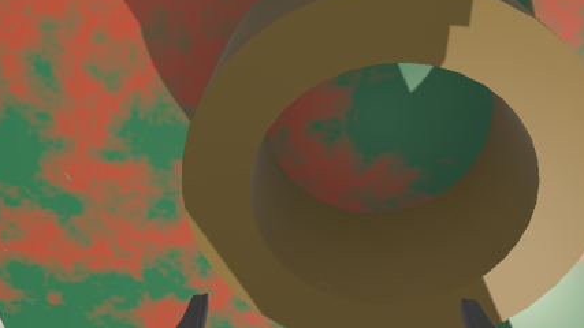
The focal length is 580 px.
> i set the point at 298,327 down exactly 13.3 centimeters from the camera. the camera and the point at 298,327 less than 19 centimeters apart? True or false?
True.
